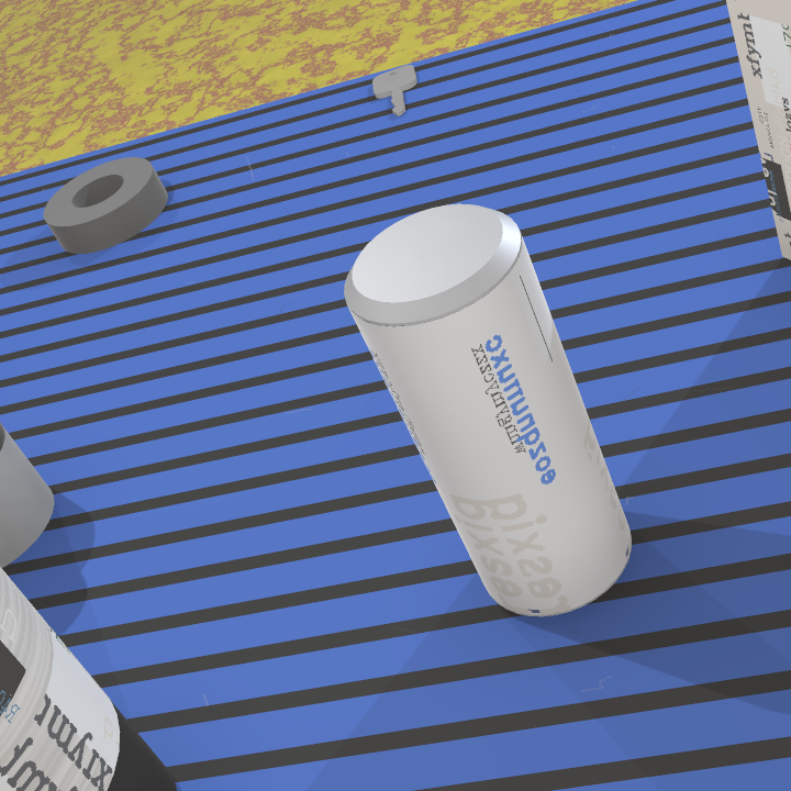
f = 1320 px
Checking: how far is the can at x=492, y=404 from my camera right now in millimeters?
approximately 374 millimeters
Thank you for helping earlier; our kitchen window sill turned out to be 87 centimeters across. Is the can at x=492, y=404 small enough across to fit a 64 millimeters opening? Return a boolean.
true
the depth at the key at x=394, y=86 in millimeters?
approximately 771 millimeters
